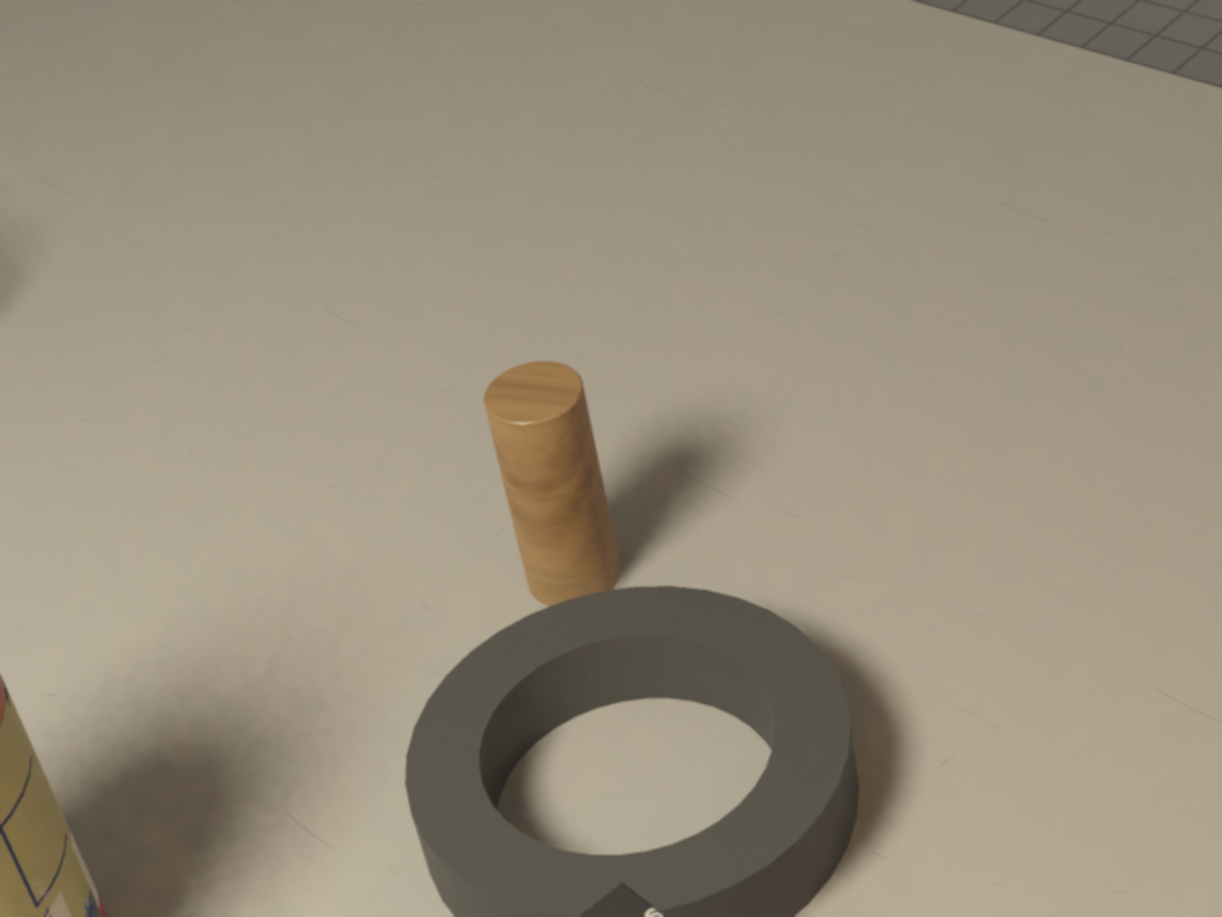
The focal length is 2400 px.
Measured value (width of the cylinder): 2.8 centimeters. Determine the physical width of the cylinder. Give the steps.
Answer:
Actual size = 2.8 cm (as stated)
So the width is 2.8 cm.
